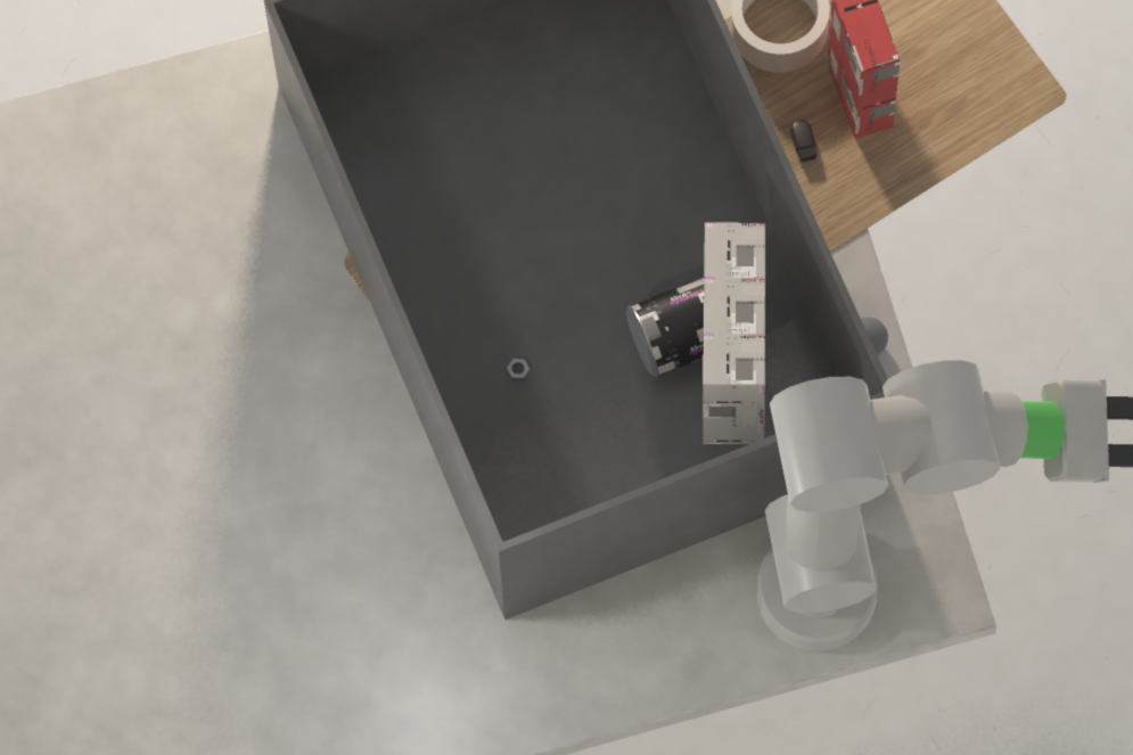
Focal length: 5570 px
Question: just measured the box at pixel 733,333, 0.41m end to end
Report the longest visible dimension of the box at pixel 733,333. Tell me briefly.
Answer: The stated value is 0.41m.

